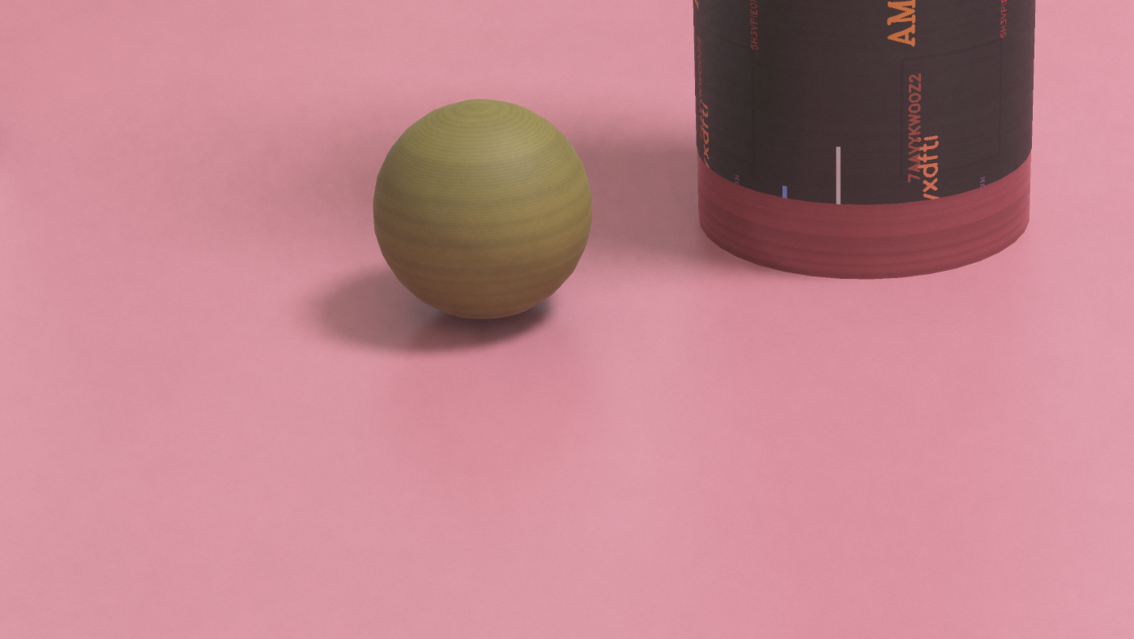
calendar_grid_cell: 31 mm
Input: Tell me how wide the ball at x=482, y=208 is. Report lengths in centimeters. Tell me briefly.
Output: Approximately 3.9 cm.
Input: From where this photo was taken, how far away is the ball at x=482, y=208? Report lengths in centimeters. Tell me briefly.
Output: Its depth is about 52.1 cm.
